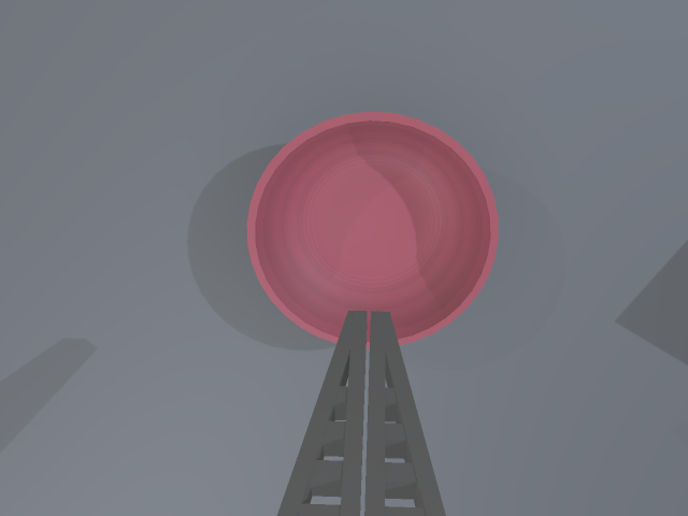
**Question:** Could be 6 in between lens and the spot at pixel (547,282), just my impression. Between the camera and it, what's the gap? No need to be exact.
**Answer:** 9 in

